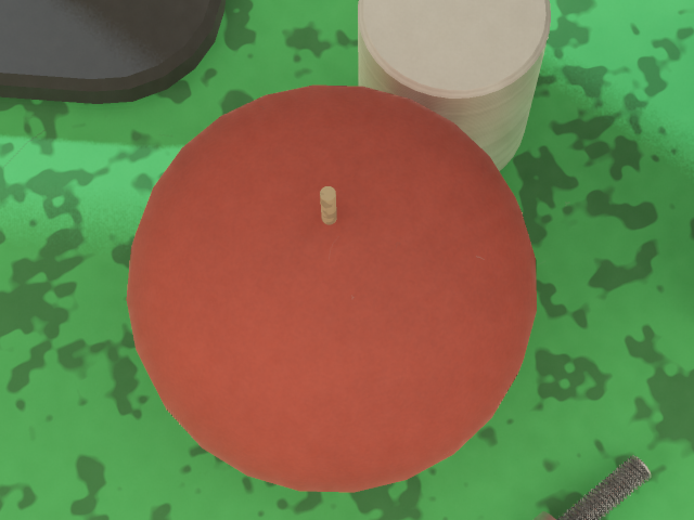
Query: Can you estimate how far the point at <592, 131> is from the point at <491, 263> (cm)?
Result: roughly 8.6cm
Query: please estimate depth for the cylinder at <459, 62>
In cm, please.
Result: It's roughly 26.8cm from the lens.
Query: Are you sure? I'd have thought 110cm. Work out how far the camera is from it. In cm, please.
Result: It's 26.8cm away.
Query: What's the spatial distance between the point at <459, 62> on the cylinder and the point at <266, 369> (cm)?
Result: About 7.5cm.
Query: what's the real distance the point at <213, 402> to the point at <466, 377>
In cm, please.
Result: I'd say 4.3cm.
